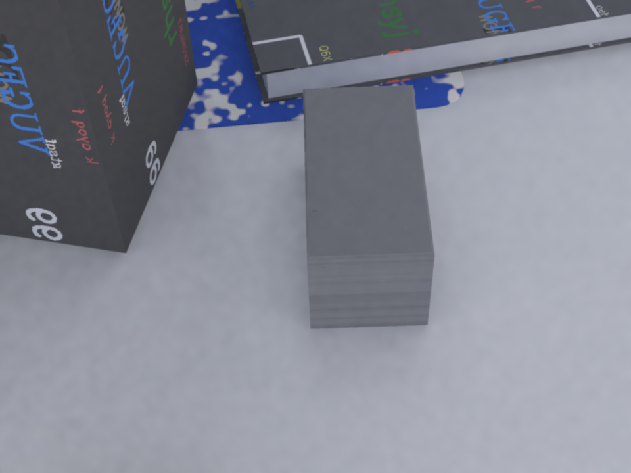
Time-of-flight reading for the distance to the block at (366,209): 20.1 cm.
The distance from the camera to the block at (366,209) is 20.1 cm.
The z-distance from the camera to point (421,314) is 20.8 cm.
